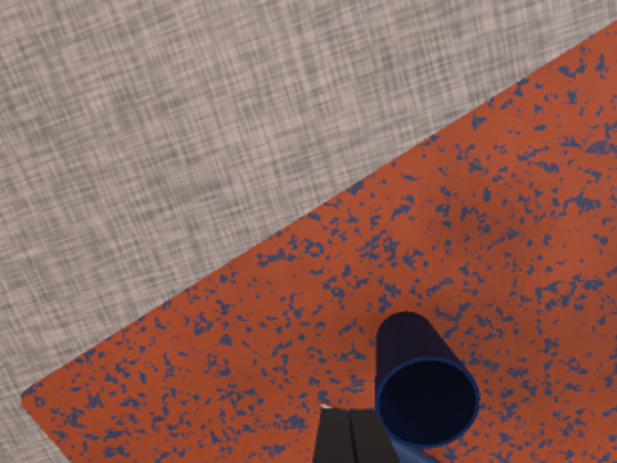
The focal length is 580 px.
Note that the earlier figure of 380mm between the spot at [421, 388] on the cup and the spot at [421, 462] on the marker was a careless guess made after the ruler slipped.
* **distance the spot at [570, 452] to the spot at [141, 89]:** 485mm
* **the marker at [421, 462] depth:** 506mm
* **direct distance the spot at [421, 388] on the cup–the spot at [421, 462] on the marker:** 94mm
